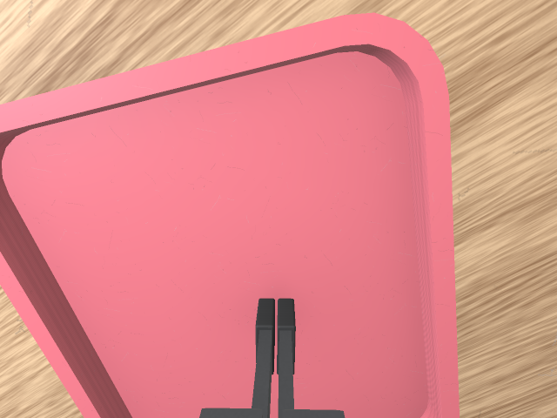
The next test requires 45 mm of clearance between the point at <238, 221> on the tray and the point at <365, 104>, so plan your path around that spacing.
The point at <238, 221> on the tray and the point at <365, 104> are 57 mm apart.
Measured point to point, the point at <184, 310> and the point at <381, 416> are 104 mm apart.
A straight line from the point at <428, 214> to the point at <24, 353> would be 176 mm long.
